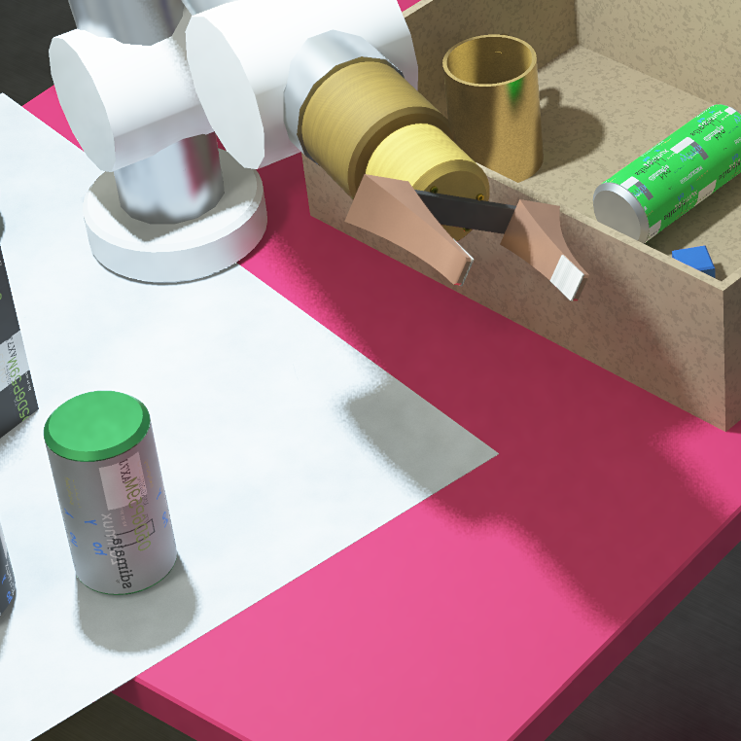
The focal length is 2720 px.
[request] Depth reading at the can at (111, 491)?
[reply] Around 168 cm
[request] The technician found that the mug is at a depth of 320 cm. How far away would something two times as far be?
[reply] 640 cm
